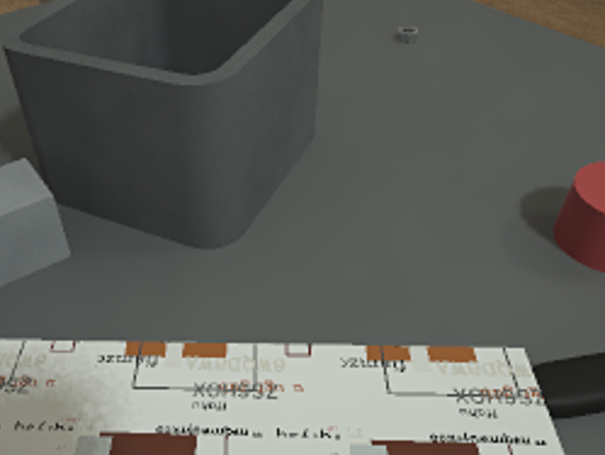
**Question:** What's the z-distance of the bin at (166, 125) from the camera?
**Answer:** 18.4 centimeters

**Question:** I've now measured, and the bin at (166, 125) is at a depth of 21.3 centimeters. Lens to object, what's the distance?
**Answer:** 21.3 centimeters

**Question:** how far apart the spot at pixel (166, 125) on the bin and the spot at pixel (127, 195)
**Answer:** 4.6 centimeters

